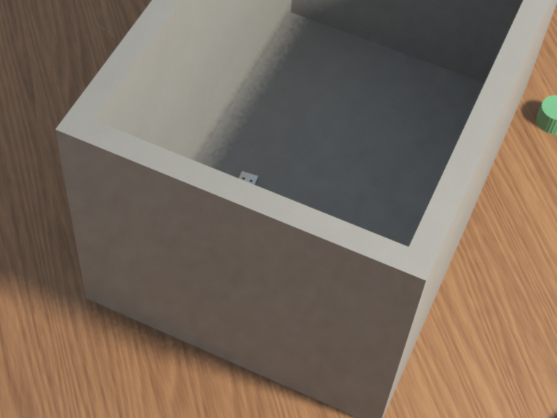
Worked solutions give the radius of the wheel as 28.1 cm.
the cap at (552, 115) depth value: 77.8 cm
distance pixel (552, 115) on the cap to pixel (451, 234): 24.1 cm
